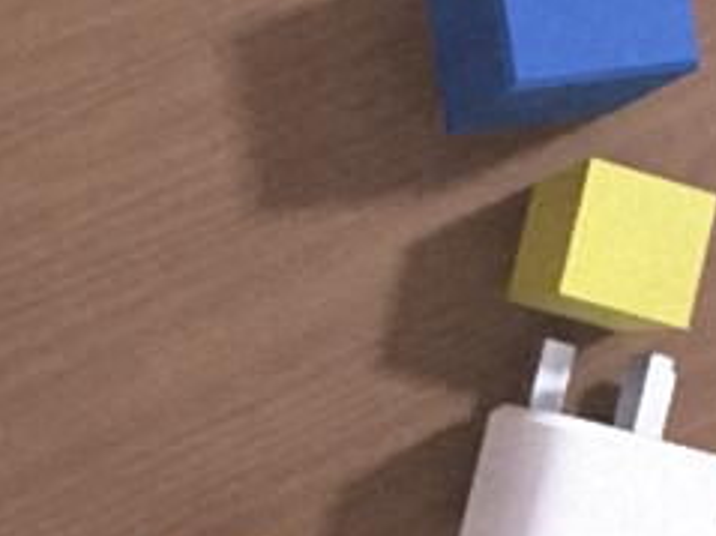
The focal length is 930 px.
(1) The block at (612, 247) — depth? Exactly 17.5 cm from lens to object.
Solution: 17.5 cm.
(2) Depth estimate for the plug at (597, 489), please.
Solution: 16.2 cm.
